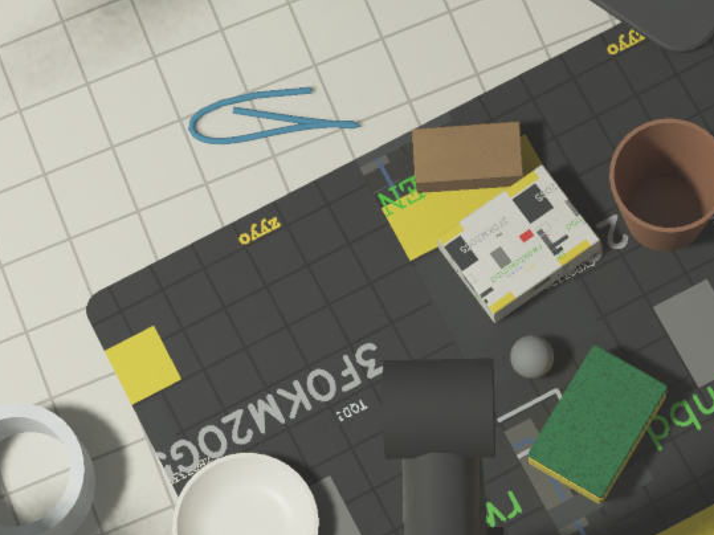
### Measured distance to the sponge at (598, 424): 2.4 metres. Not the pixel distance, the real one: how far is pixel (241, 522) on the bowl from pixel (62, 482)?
~0.16 metres

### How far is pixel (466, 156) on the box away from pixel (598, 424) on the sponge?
~0.27 metres

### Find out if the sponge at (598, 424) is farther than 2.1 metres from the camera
Yes

